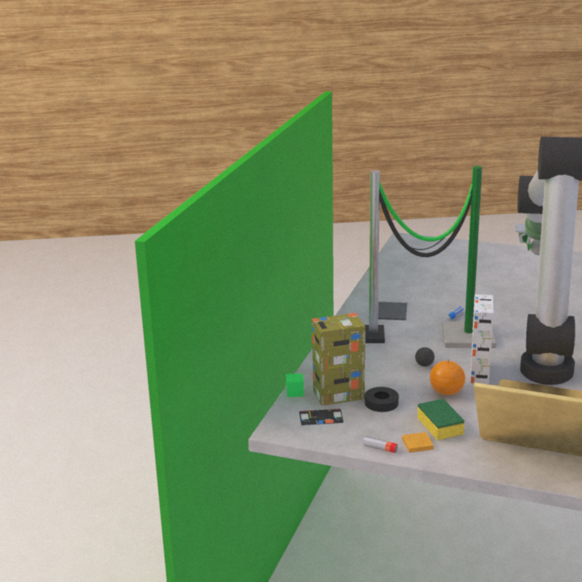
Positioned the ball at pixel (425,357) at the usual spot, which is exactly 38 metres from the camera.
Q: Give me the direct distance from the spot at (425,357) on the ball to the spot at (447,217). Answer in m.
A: About 3.26 metres
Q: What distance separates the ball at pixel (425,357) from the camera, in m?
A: 38 metres can't be right. It looks like about 2.24 metres.
